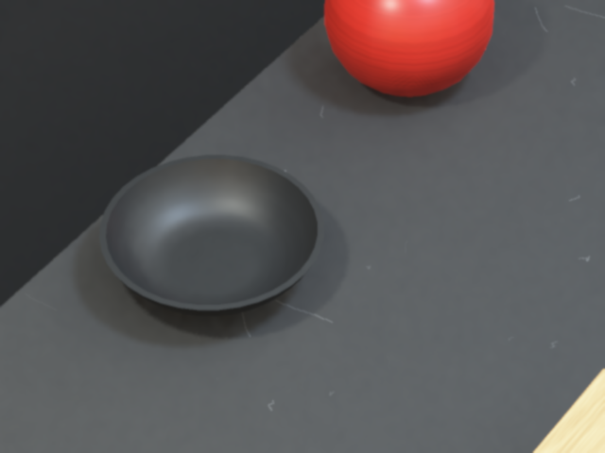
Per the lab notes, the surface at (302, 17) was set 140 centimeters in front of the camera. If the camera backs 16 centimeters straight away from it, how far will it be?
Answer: 156 centimeters.
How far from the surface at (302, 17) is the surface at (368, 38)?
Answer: Roughly 40.2 centimeters.
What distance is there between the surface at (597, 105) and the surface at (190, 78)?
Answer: Roughly 34.5 centimeters.
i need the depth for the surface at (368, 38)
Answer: Roughly 100.2 centimeters.
